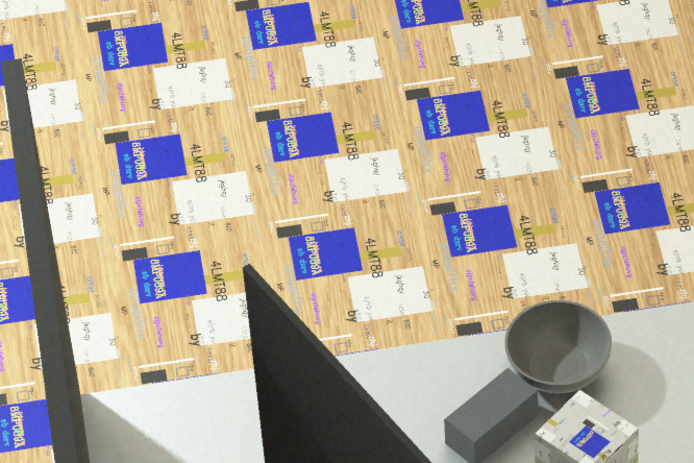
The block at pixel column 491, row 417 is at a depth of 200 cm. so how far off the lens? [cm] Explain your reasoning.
Depth: about 200.0 cm (given)
No estimate is needed, so the answer is 200.0 cm.
